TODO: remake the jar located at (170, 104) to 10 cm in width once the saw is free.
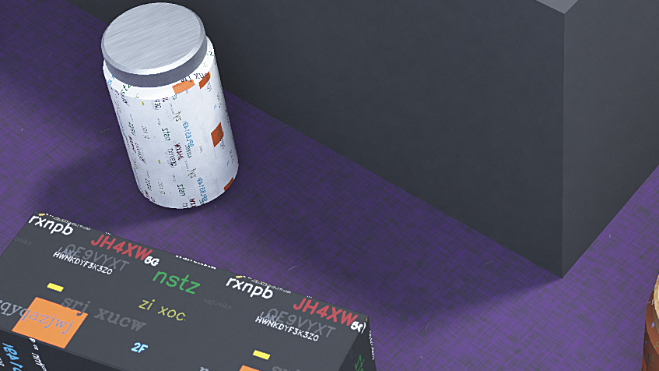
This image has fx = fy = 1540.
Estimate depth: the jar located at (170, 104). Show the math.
Actual span ≈ 6.2 cm
Opposite edges: (117, 118), (222, 92)
Span in the image = √((222 - 117)² + (118 - 92)²) = 108 px
Distance from the camera = focal length × actual span / span in the image = 1540 × 6.2 / 108 = 88.4 cm
